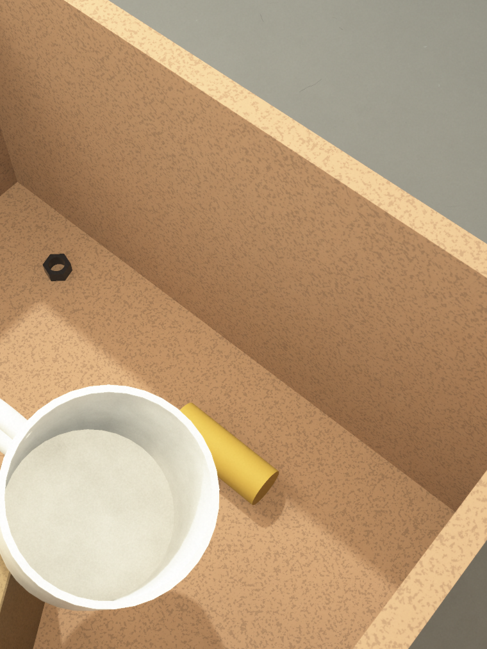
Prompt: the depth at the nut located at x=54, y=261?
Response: It's roughly 624mm from the lens.

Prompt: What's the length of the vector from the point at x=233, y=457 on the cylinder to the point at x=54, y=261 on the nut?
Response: It comes to 189mm.

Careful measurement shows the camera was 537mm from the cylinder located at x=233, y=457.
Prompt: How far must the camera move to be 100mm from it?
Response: That comes to 437mm.

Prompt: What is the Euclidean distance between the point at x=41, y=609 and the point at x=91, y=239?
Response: It comes to 247mm.

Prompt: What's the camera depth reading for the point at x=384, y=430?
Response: 537mm.

